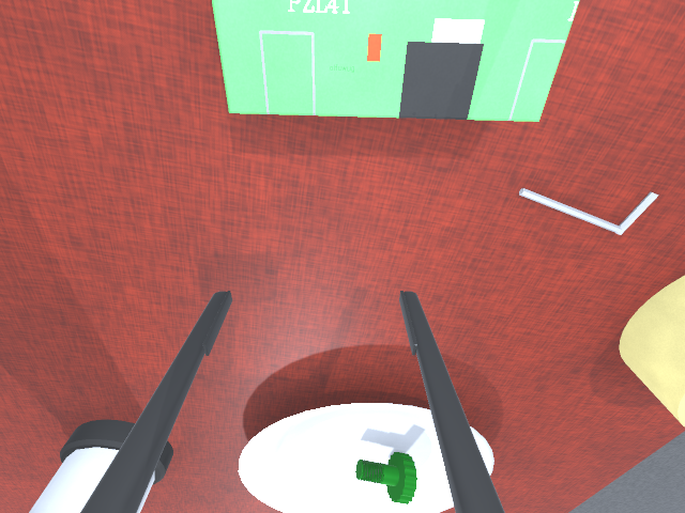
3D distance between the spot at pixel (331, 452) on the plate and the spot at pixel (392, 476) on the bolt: 0.06 m
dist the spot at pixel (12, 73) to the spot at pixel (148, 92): 0.057 m
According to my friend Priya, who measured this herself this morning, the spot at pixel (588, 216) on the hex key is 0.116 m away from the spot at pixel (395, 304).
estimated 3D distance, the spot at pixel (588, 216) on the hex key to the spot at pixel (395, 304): 0.116 m
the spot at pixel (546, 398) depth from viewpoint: 0.261 m
